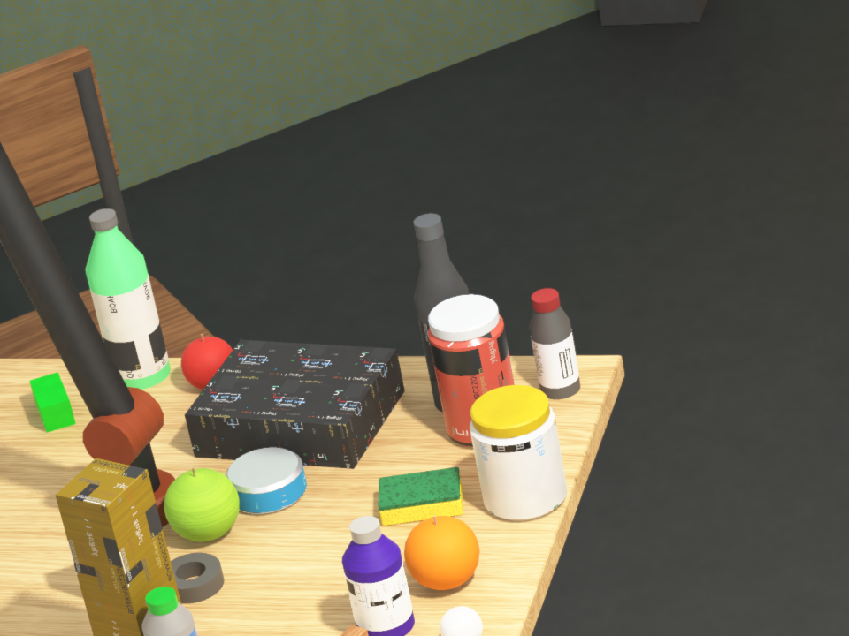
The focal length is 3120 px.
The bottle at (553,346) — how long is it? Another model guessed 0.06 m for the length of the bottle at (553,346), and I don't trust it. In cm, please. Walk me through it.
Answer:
Distance from the camera: about 342.1 cm
Endpoints: (543, 288), (562, 398)
Span in the image = sqrt((562 - 543)^2 + (398 - 288)^2) = 112 px
True span = distance from the camera * span in the image / focal length = 342.1 * 112 / 3120 = 12.3 cm
